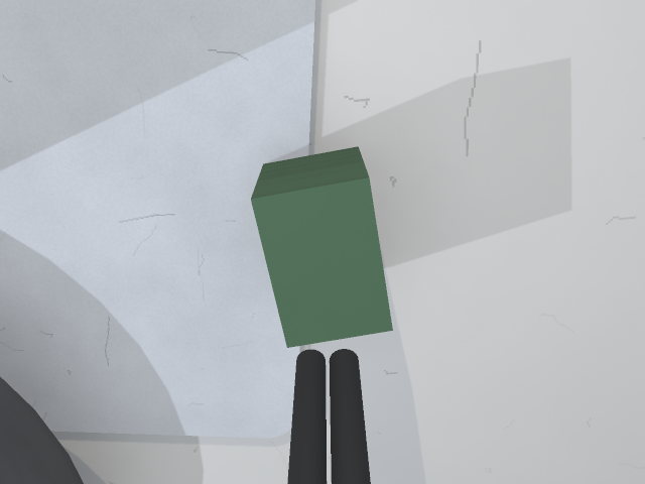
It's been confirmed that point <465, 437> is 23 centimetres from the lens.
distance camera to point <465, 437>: 23 centimetres.
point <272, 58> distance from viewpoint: 17 centimetres.
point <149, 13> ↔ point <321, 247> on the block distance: 9 centimetres.
